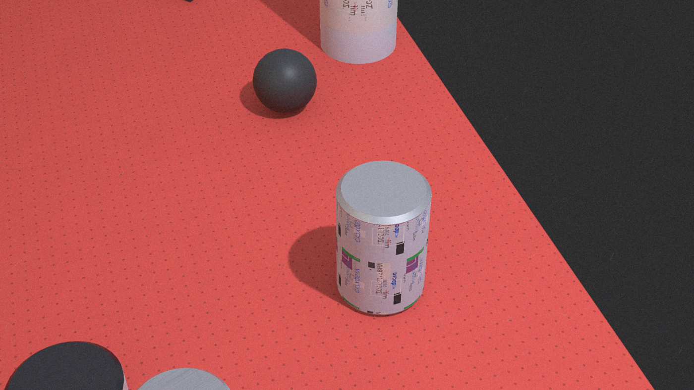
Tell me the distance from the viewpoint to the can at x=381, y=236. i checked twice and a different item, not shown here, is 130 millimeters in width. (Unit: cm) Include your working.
Physical span ≈ 7.2 cm
Edges: (336, 238), (428, 238)
Span in the image = 428 - 336 = 92 px
Focal length ≈ 890 px
Depth = focal length * physical span / span in the image = 890 * 7.2 / 92 = 69.7 cm
